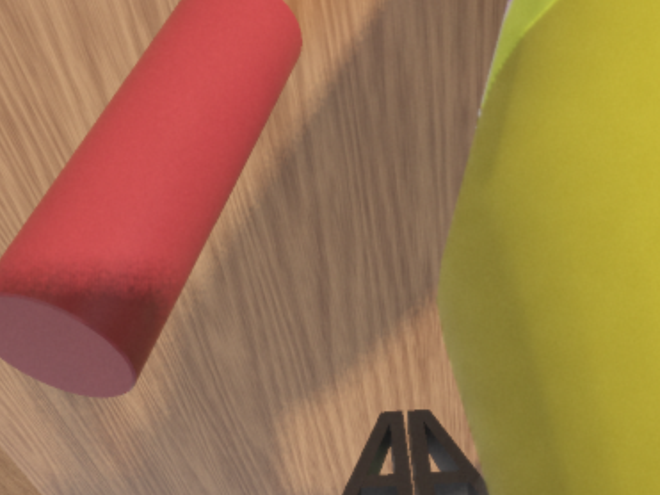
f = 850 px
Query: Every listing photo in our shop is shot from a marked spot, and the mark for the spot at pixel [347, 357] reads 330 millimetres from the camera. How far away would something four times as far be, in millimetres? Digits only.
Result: 1320
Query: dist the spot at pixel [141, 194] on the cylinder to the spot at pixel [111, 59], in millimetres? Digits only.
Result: 93
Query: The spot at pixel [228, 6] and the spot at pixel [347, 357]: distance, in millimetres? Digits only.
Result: 169
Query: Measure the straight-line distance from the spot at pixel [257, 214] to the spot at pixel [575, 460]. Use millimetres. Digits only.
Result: 232
